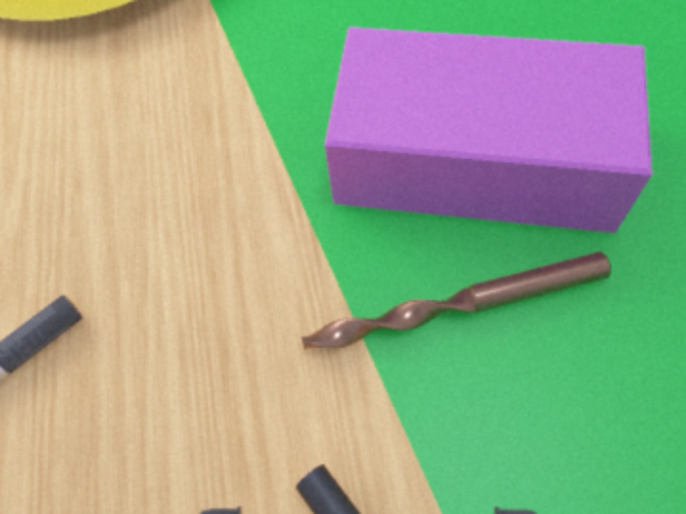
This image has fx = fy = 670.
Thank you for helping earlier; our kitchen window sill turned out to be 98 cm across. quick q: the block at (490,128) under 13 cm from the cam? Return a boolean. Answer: False
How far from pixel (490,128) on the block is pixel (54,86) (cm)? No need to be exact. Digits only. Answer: 18
